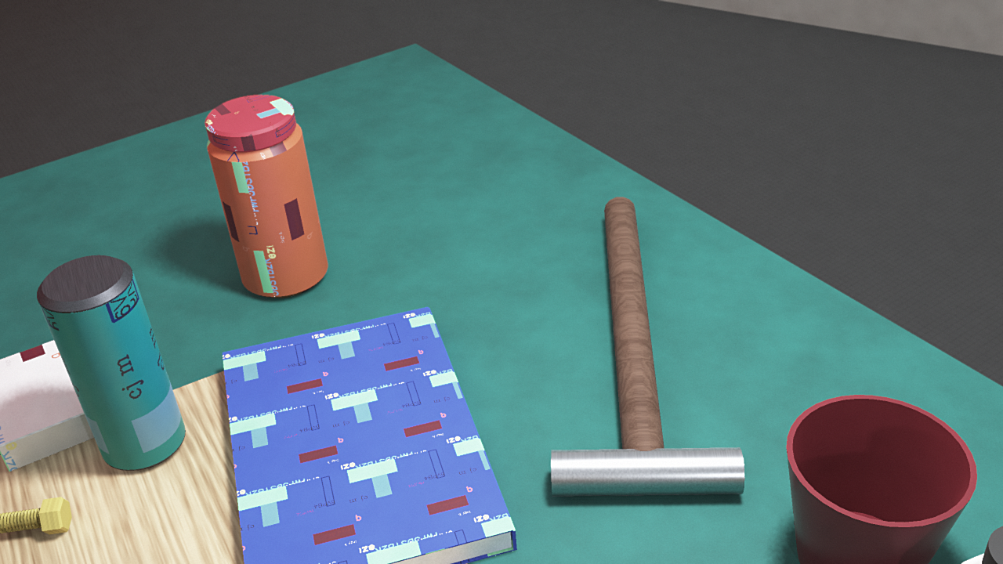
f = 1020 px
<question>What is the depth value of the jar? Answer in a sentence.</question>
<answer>The range from the camera to the jar is 0.724 metres.</answer>
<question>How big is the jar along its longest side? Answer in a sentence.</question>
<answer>The longest visible dimension of the jar is 0.151 metres.</answer>
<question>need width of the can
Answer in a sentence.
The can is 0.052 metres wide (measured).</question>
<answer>Edge to edge, the can spans 0.052 metres.</answer>
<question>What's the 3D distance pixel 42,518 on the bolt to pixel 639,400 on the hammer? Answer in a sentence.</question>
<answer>A straight line from pixel 42,518 on the bolt to pixel 639,400 on the hammer would be 0.361 metres long.</answer>
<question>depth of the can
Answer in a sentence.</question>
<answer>The depth of the can is 0.592 metres.</answer>
